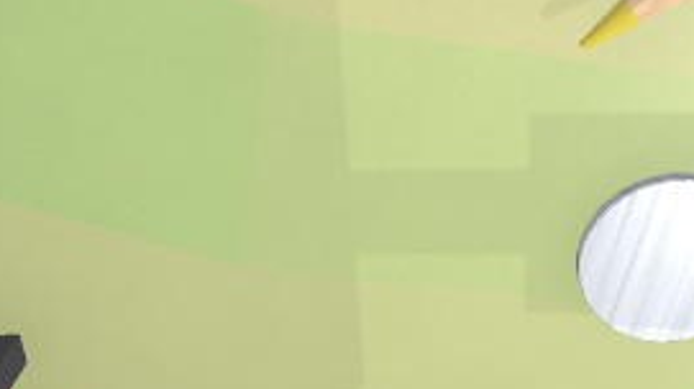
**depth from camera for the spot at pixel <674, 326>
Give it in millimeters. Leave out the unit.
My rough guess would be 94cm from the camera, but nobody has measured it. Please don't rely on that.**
108

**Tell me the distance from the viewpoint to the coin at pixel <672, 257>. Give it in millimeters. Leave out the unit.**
104

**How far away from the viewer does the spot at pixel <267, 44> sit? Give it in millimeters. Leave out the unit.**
98

